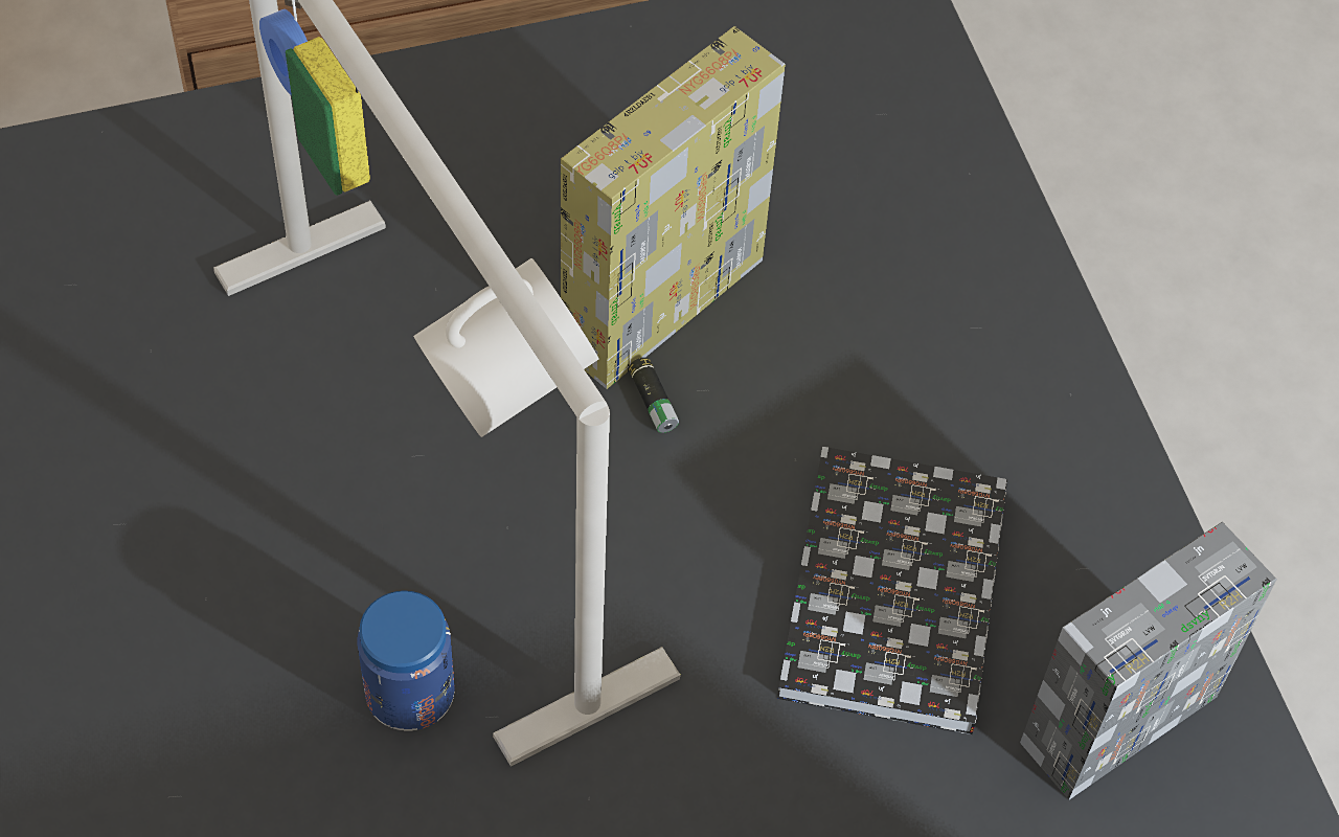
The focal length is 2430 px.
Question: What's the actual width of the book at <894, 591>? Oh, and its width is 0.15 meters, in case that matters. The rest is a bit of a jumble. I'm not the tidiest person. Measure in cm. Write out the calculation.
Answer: Physical size = 15.0 cm (from the question)
No estimate is needed, so the answer is 15.0 cm.
